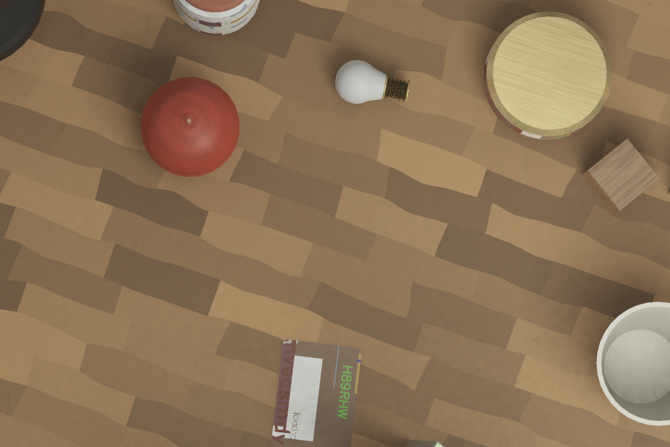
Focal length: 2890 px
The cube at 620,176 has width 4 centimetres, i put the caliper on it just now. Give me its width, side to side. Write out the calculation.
Real span ≈ 4.0 cm (from the question)
So the width is 4.0 cm.
